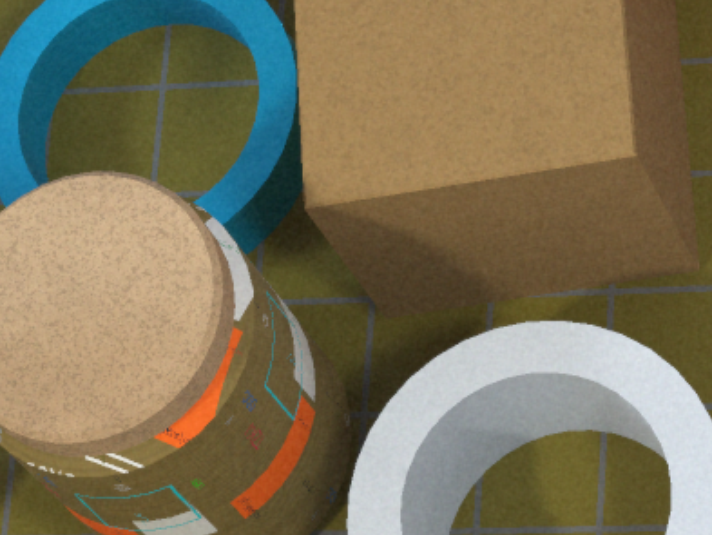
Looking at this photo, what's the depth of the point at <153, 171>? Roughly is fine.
127 cm

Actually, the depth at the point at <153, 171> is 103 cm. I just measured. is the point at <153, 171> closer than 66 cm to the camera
no

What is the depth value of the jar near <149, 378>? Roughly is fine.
90 cm

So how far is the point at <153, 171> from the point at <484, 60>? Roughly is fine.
12 cm

